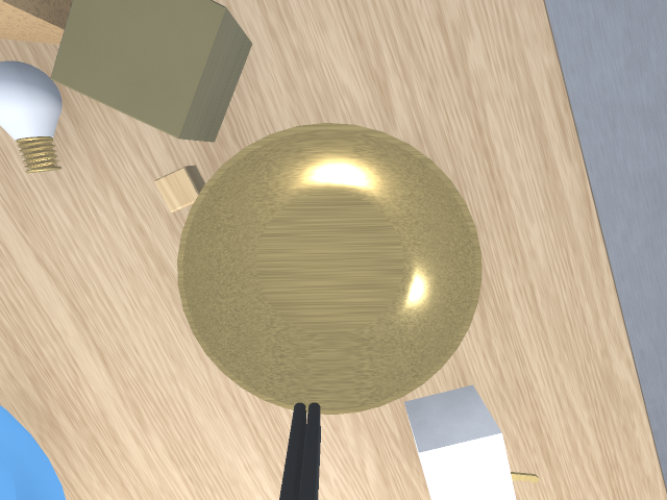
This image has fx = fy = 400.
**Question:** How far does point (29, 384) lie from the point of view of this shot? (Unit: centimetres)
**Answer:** 26.4 centimetres

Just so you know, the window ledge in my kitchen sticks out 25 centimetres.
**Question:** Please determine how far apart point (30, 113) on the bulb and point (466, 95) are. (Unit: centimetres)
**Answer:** 22.6 centimetres

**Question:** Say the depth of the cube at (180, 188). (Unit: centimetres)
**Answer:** 21.5 centimetres

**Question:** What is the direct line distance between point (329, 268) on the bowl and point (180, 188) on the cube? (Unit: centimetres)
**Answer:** 9.5 centimetres

